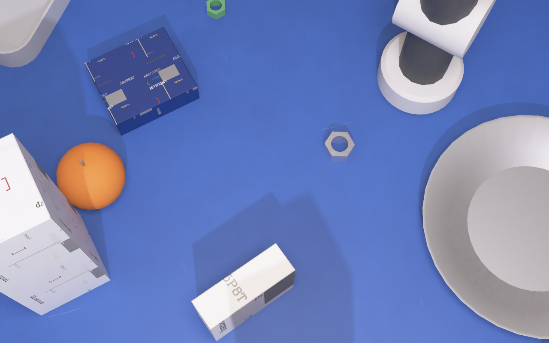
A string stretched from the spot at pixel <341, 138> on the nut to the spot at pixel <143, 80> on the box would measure 0.204 m.
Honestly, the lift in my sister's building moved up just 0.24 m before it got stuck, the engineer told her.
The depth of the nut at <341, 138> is 0.734 m.
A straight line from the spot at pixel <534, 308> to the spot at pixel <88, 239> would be 0.408 m long.
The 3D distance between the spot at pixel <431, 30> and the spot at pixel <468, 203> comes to 0.182 m.
